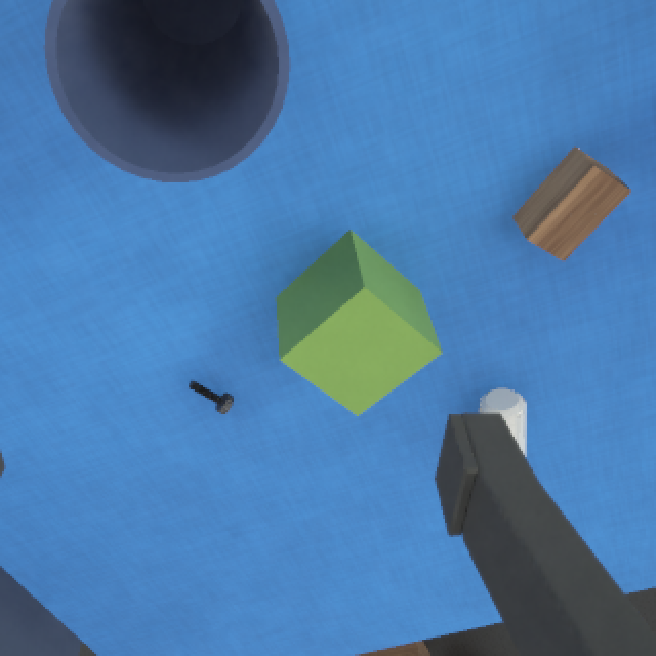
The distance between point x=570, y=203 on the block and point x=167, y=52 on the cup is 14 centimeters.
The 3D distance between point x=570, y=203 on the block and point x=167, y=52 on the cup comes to 14 centimeters.
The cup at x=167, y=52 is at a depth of 21 centimeters.
